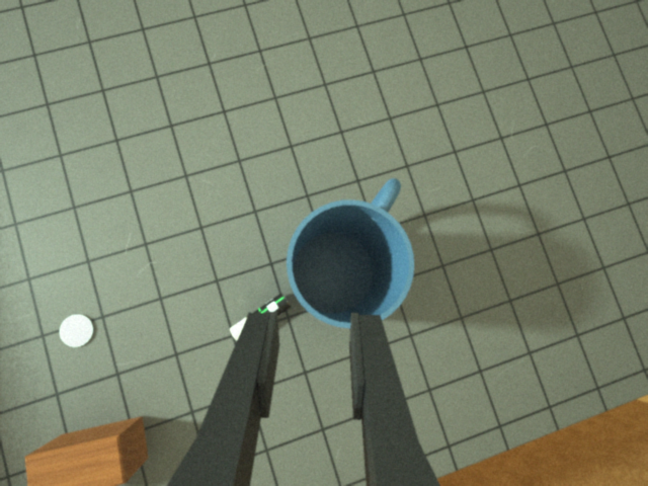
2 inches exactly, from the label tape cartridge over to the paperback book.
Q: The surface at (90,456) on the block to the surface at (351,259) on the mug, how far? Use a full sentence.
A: Between the surface at (90,456) on the block and the surface at (351,259) on the mug, the distance is 9.2 inches.
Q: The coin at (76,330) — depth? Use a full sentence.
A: Seen from the camera, the coin at (76,330) lies at a depth of 12.1 inches.
